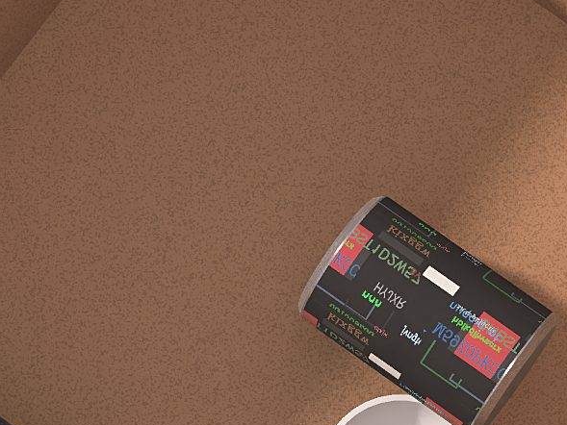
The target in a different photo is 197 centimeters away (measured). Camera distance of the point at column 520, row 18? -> 170 centimeters
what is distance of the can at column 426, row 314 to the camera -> 159 centimeters
